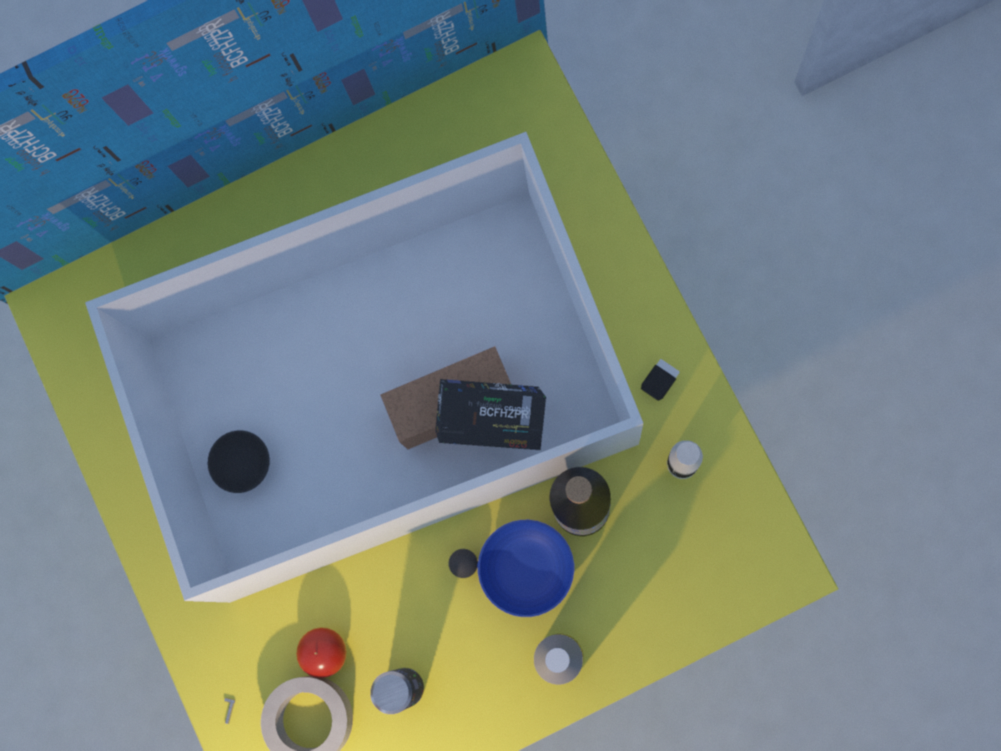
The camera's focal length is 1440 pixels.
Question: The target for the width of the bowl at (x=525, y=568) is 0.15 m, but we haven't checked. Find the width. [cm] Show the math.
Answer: Distance from the camera: about 193.5 cm
Edge pixels: (478, 568), (573, 568)
Size in pixels = 573 - 478 = 95 px
Actual size = distance from the camera * size in pixels / focal length = 193.5 * 95 / 1440 = 12.8 cm
